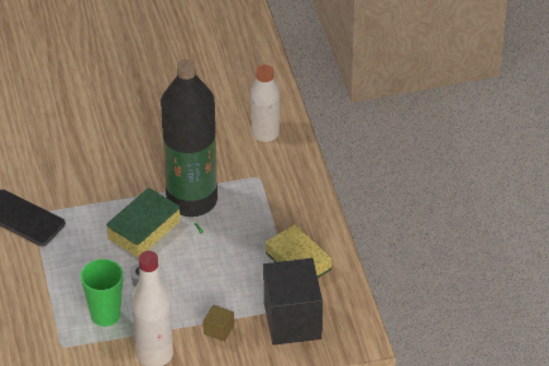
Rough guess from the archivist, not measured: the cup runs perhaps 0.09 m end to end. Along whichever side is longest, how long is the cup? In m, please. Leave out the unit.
0.11

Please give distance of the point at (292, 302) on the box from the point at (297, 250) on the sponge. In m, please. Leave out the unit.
0.18

